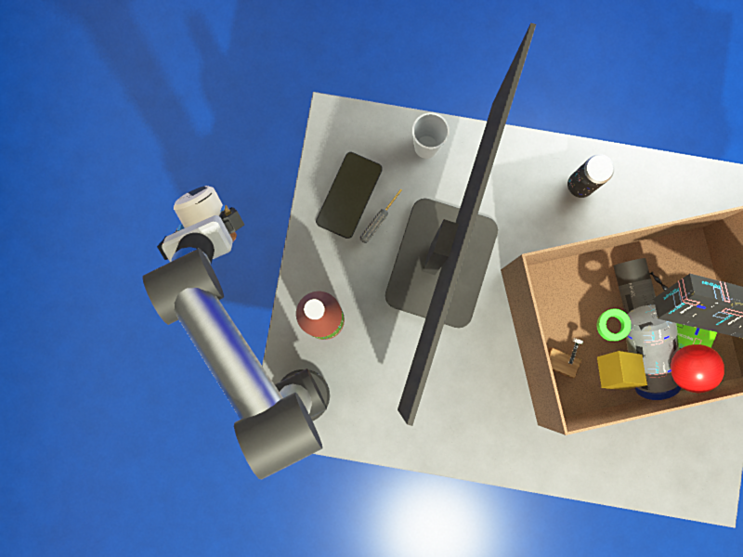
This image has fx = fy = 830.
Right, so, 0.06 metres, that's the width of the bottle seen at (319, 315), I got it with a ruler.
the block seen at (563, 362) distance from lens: 1.16 metres
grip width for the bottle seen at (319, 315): 0.06 metres
